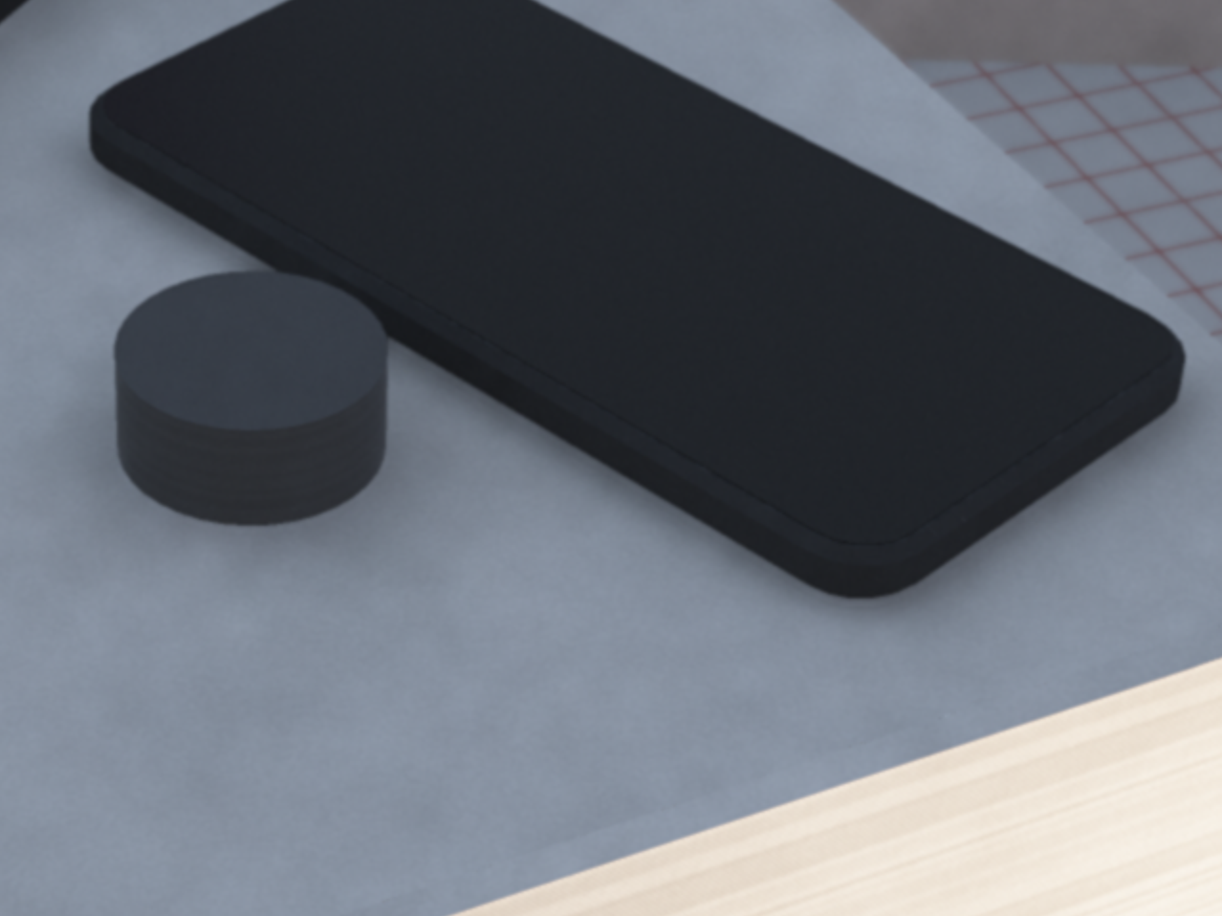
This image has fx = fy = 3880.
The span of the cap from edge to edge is 0.034 metres.
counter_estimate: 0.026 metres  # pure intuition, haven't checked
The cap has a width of 0.034 metres.
